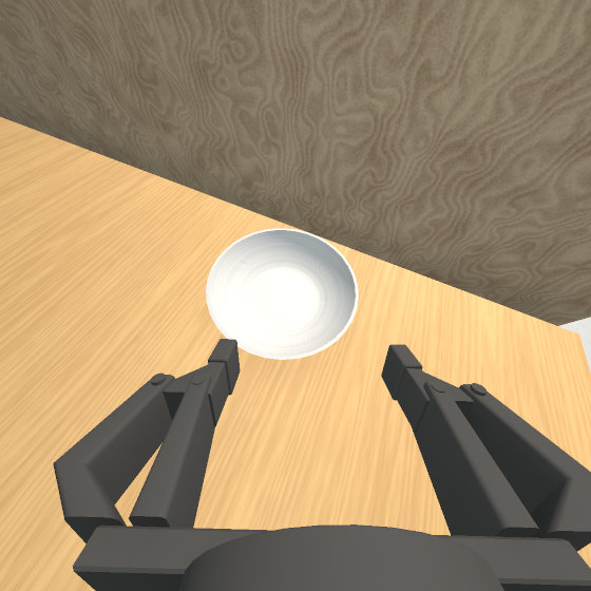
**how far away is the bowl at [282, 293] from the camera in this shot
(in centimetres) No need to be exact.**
23 cm

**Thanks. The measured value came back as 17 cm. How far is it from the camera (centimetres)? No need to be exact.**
17 cm

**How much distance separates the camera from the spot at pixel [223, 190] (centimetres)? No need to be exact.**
24 cm

